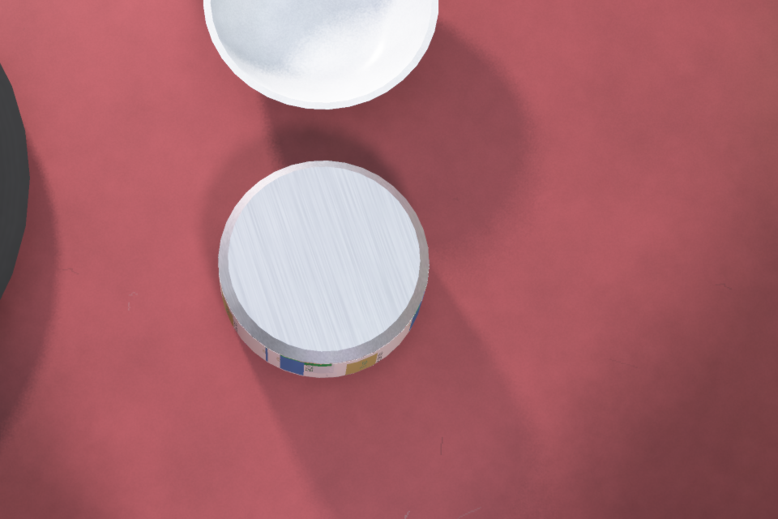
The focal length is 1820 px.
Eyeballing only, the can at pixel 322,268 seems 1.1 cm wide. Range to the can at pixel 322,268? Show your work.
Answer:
Physical size ≈ 8.4 cm
Opposite edges: (221, 239), (422, 298)
Size in the image = √((422 - 221)² + (298 - 239)²) = 209 px
Distance from the camera = focal length × physical size / size in the image = 1820 × 8.4 / 209 = 73.1 cm
